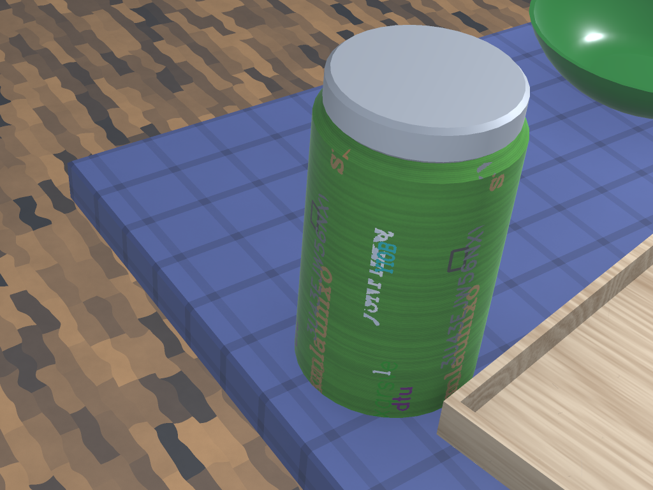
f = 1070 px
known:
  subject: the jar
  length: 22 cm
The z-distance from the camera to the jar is 52 cm.
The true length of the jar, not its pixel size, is 22 cm.
